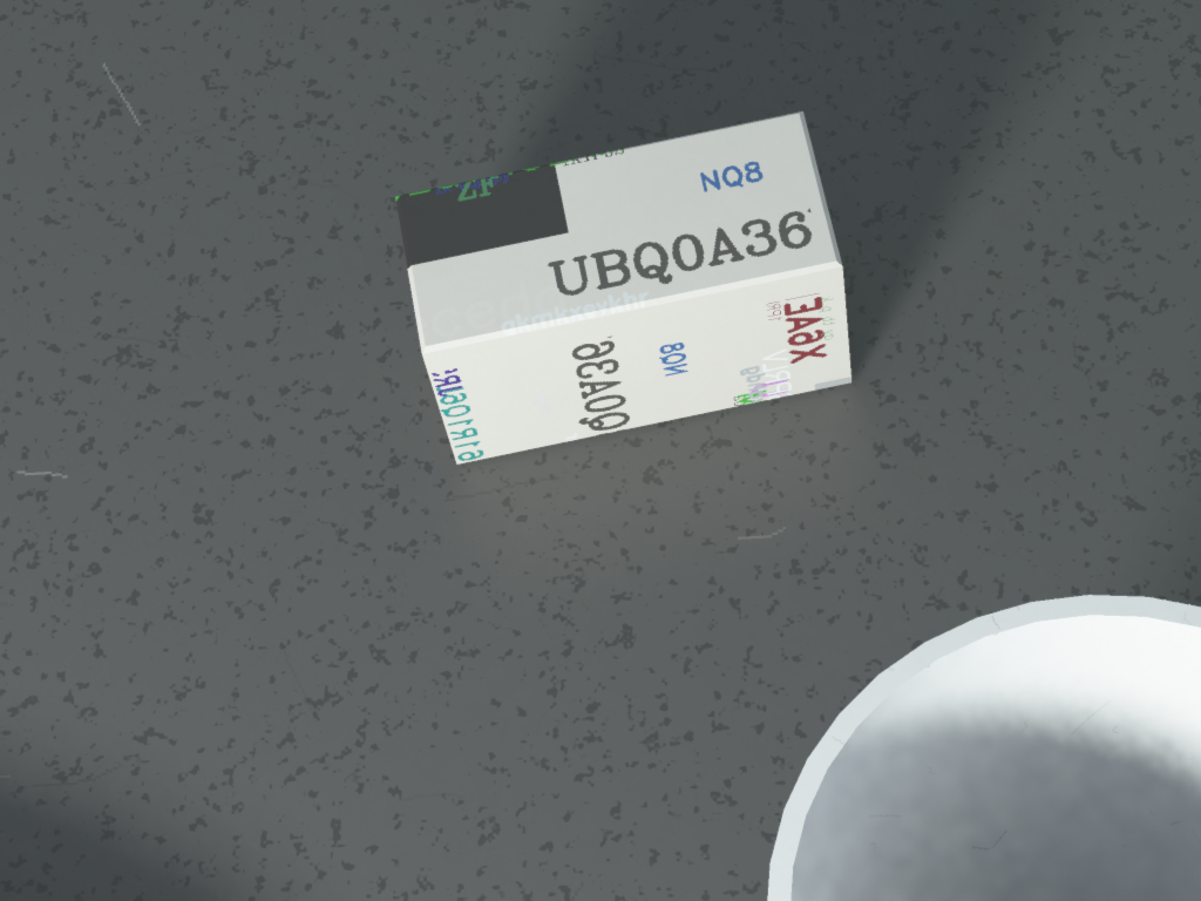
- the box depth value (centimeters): 50.3
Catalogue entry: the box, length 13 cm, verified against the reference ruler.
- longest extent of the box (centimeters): 13
